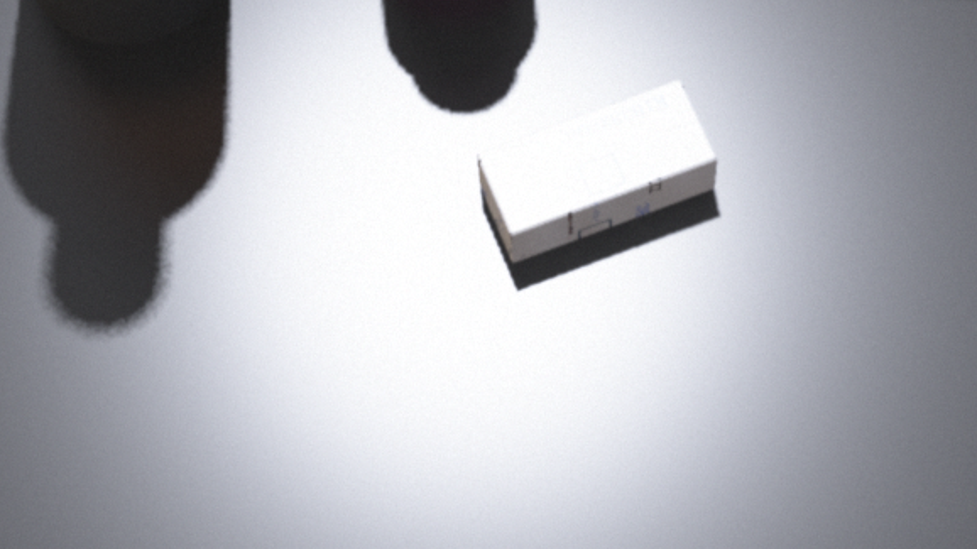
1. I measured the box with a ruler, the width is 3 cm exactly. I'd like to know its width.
3 cm
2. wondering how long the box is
approx. 6 cm
